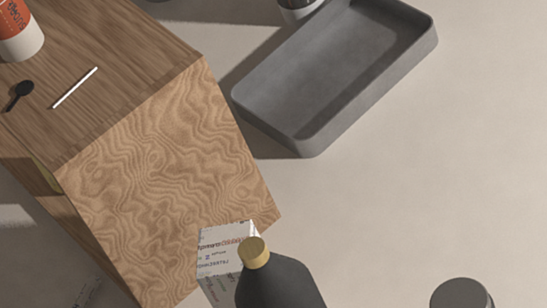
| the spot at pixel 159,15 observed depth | 209 centimeters. |
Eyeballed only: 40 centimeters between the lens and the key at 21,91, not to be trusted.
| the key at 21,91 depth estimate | 155 centimeters. |
